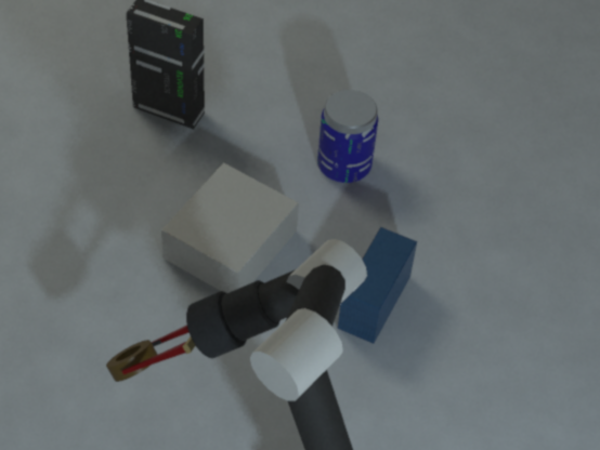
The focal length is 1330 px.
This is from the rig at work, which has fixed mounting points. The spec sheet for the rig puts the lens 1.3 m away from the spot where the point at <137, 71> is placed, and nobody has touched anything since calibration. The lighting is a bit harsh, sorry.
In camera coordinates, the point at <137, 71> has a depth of 1.3 m.
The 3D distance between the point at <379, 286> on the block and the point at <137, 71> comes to 0.3 m.
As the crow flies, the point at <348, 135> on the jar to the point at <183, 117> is 0.2 m.
